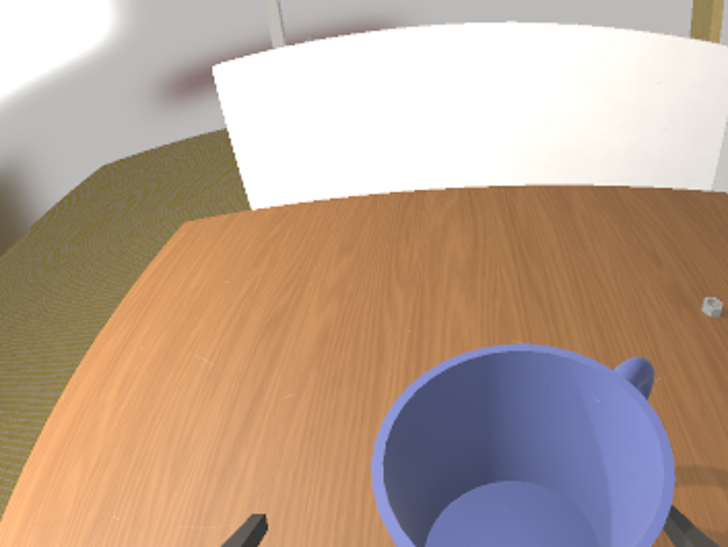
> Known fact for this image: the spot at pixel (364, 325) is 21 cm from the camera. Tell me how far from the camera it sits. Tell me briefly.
Using the given value, 21 cm.
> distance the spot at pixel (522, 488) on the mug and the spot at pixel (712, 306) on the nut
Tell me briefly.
14 cm
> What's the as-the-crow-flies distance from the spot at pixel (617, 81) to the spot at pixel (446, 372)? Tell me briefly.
I get 40 cm.
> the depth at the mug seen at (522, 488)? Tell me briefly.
That's 12 cm.
